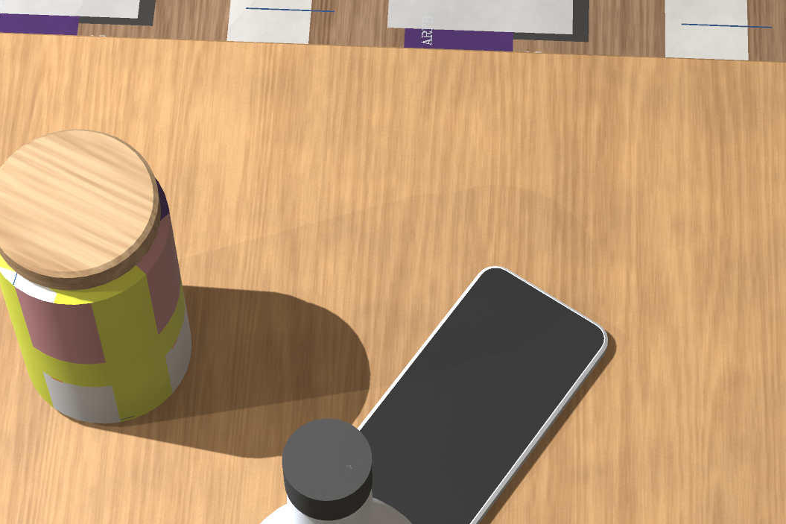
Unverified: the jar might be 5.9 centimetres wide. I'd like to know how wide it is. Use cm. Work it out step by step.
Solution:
Distance from the camera ~ 103.7 cm
Opposite edges: (4, 297), (176, 254)
Size in the image = sqrt((176 - 4)**2 + (297 - 254)**2) = 177 px
Focal length ~ 2350 px
True size = distance from the camera * size in the image / focal length = 103.7 * 177 / 2350 = 7.8 cm
